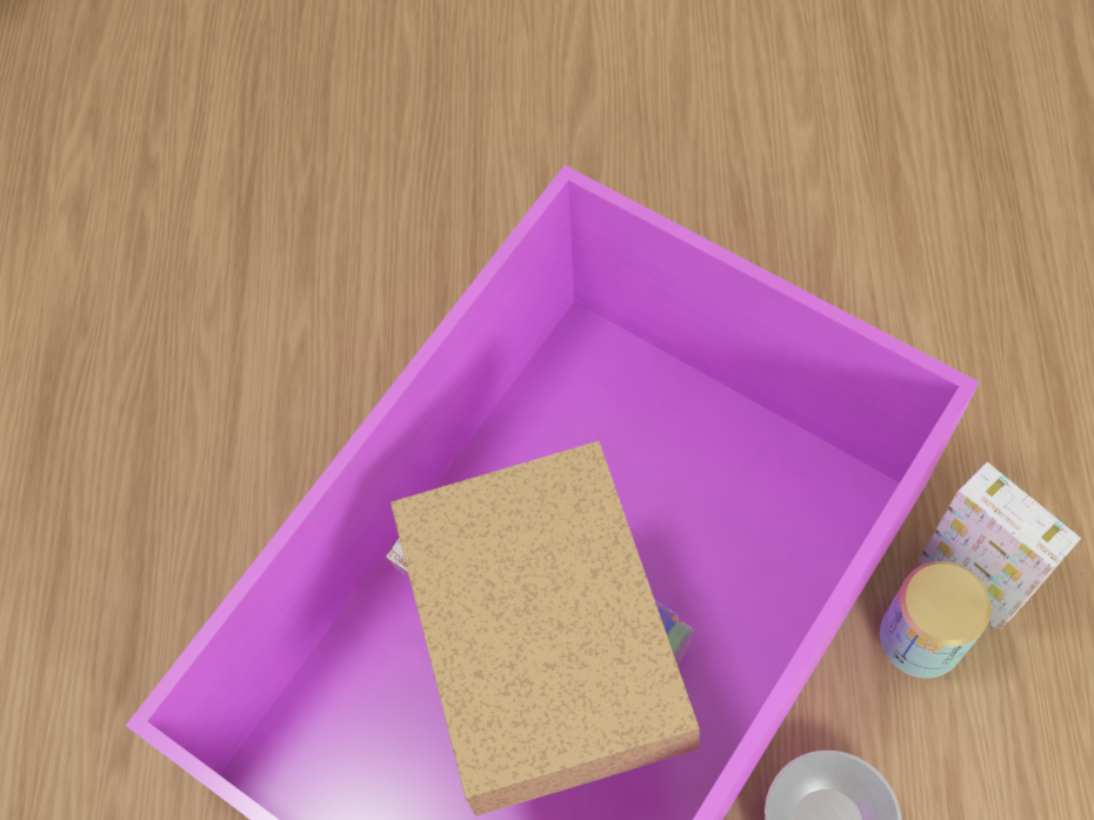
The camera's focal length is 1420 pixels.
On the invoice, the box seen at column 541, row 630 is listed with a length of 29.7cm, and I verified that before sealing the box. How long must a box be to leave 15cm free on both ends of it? It works out to 59.7cm.
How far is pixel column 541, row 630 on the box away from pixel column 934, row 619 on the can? I get 39.5cm.
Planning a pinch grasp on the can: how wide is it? 8.2cm
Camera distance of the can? It's 137cm away.
